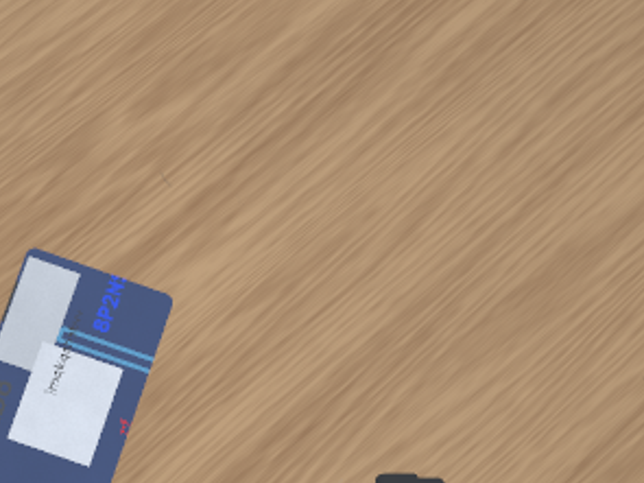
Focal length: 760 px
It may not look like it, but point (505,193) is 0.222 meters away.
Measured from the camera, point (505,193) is 0.222 meters away.
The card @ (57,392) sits 0.187 meters from the camera.
